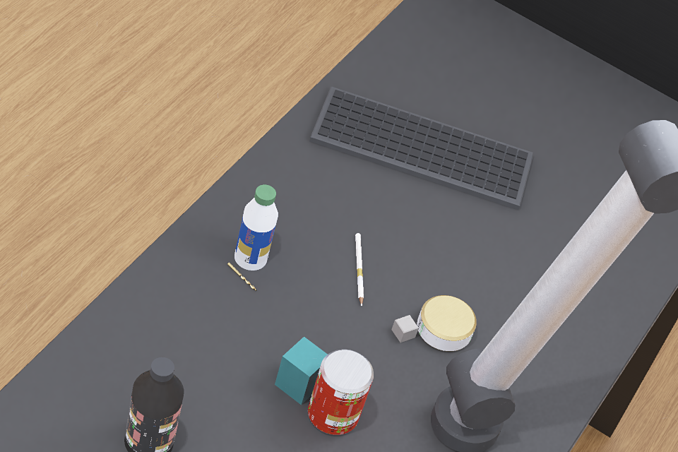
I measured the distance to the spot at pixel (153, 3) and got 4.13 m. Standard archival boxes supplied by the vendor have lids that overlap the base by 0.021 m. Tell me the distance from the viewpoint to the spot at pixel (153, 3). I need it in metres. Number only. 4.13
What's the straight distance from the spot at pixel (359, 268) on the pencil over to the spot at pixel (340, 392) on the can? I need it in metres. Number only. 0.33
